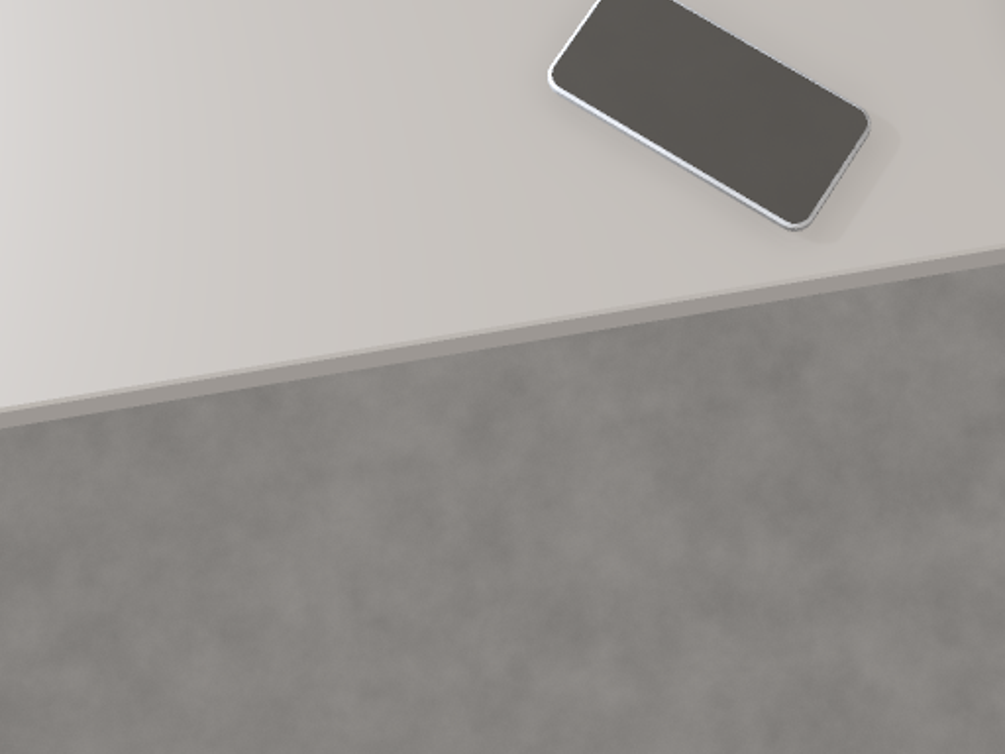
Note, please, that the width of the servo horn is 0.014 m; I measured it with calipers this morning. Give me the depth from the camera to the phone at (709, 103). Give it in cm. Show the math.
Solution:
Real span ~ 7.7 cm
Opposite edges: (673, 161), (745, 39)
Span in pixels = sqrt((745 - 673)**2 + (161 - 39)**2) = 142 px
Focal length ~ 3000 px
Depth = focal length * real span / span in pixels = 3000 * 7.7 / 142 = 162.7 cm
